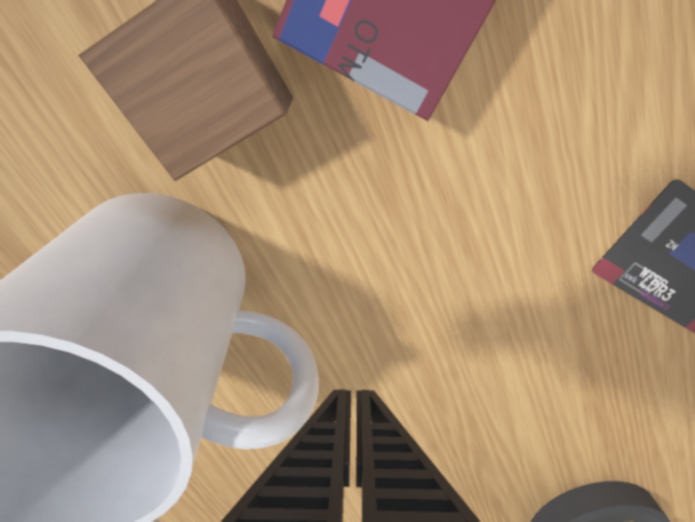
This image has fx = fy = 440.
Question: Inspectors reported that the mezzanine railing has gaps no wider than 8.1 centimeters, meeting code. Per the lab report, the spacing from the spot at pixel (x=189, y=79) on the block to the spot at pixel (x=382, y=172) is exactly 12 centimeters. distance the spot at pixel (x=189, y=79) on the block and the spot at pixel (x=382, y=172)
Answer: 12 centimeters

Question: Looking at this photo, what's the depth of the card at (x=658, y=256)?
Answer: approx. 29.8 centimeters

